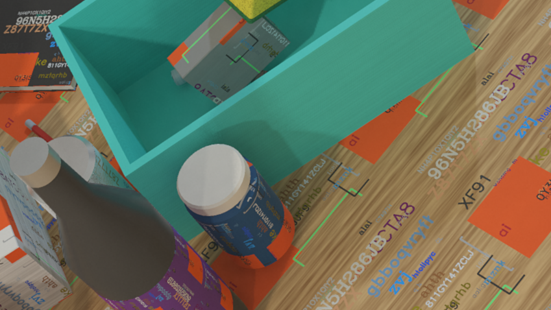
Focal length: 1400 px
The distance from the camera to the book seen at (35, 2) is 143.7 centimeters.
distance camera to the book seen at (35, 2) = 143.7 centimeters
